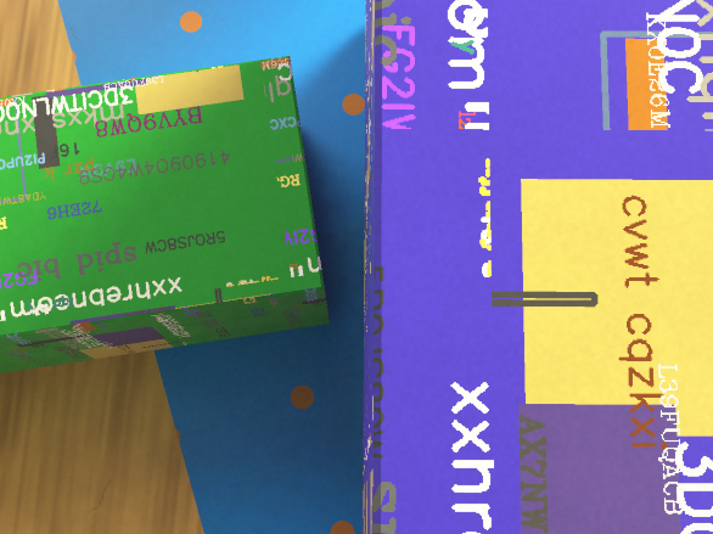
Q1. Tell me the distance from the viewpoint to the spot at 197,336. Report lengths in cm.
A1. 41.3

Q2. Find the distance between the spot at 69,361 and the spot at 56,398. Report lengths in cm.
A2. 1.3

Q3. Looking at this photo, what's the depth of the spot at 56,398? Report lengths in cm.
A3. 42.8

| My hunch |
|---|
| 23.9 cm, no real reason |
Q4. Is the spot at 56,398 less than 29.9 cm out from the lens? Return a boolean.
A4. false

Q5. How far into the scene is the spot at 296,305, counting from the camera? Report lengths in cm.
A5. 38.2

